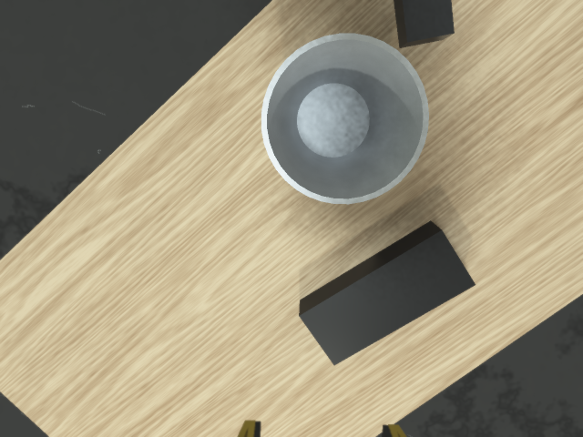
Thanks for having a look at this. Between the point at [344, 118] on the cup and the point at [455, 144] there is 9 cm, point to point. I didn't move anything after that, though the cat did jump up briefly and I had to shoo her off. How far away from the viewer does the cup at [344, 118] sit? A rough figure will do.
34 cm.
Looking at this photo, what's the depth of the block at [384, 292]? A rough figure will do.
34 cm.
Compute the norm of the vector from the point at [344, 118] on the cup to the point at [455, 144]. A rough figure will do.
9 cm.
